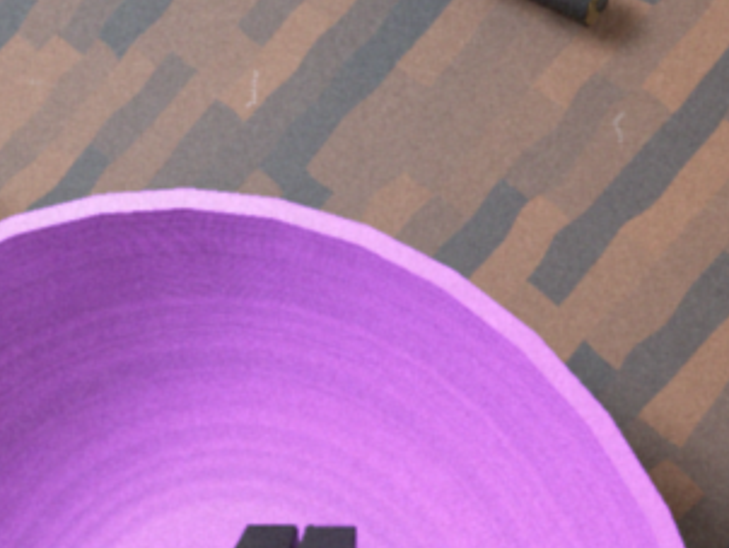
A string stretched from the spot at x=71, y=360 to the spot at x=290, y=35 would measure 8.4 cm.
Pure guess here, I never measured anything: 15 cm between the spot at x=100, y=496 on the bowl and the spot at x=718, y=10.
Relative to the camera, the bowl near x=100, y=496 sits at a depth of 16.5 cm.
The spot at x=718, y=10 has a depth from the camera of 16 cm.
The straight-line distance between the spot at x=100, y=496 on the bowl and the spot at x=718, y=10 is 15.9 cm.
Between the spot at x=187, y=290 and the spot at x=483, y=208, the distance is 6 cm.
